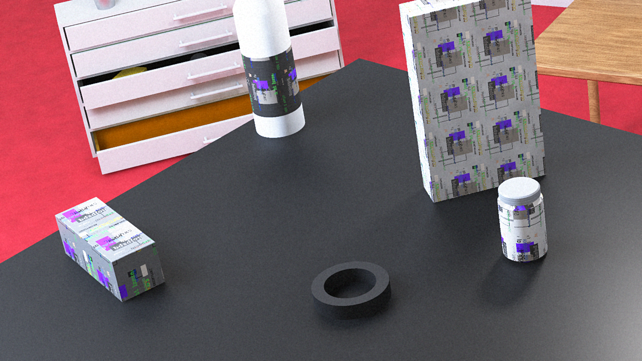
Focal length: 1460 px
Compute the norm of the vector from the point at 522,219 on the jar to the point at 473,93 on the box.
about 0.25 metres
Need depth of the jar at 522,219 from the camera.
about 2.05 metres
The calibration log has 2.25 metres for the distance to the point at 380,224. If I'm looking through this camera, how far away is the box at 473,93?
about 2.21 metres
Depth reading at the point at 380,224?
2.25 metres
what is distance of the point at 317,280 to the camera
about 2.1 metres
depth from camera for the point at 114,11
about 4.26 metres
